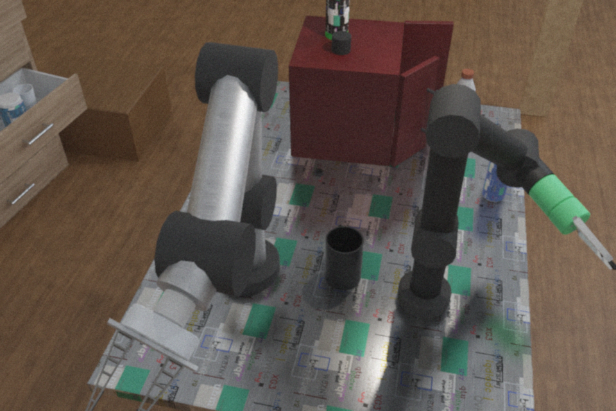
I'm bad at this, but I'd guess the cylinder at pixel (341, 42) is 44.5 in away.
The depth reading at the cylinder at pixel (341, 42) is 56.3 in.
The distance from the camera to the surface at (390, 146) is 60 in.
